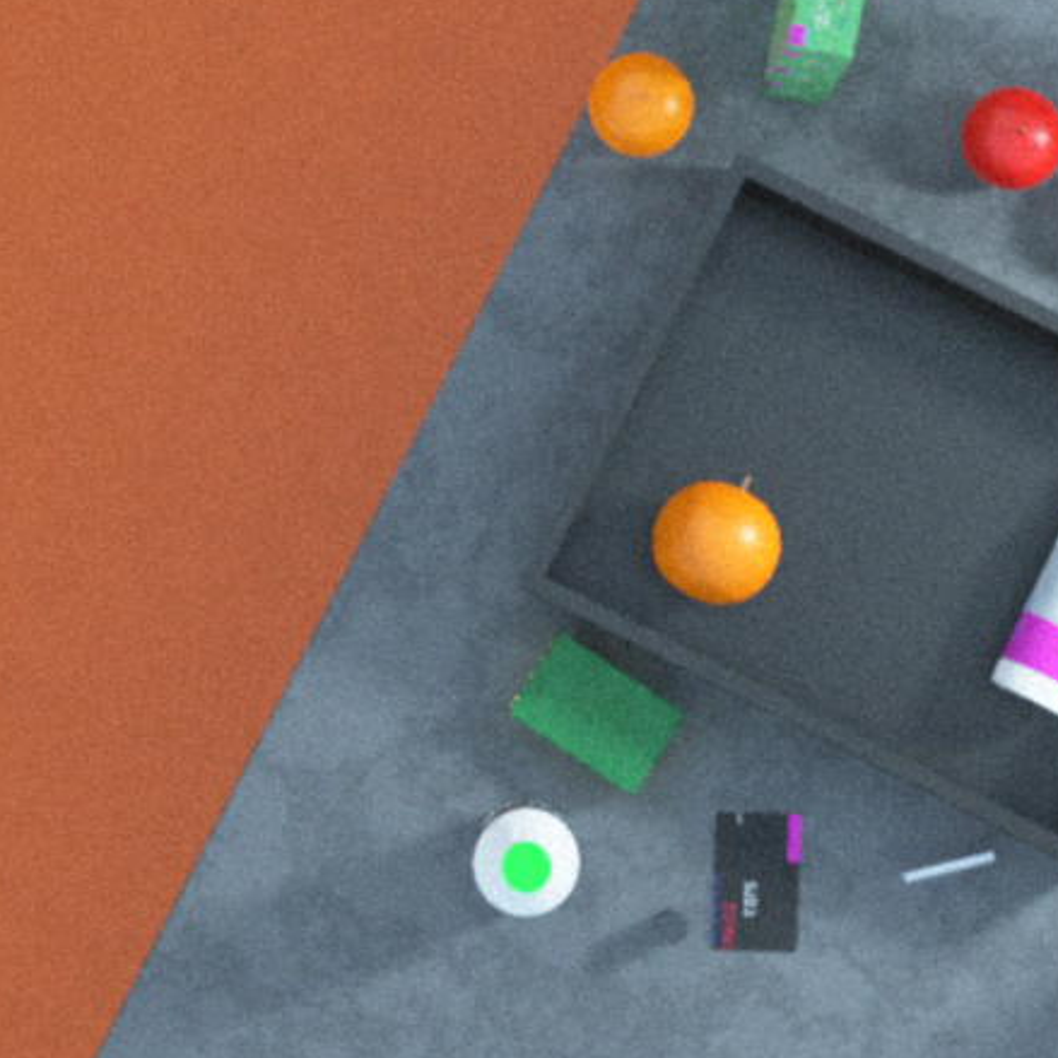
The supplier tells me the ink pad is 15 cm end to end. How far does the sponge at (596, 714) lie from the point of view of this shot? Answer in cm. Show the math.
True span ≈ 9.3 cm
Edge pixels: (535, 672), (659, 755)
Apparent span = √((659 − 535)² + (755 − 672)²) = 149 px
Focal length ≈ 3280 px
Distance = focal length × true span / apparent span = 3280 × 9.3 / 149 = 204.7 cm
